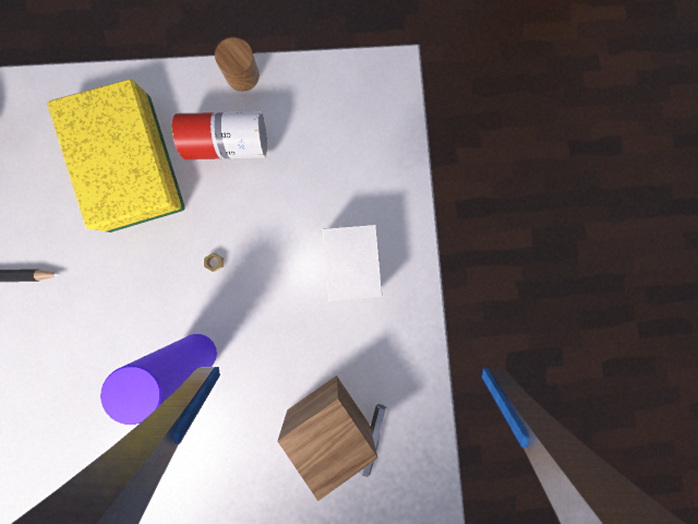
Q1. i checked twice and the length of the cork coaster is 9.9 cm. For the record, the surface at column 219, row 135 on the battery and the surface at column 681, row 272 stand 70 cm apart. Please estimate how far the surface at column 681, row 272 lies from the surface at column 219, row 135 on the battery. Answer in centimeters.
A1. Straight-line distance, the surface at column 219, row 135 on the battery to the surface at column 681, row 272: 70 cm.

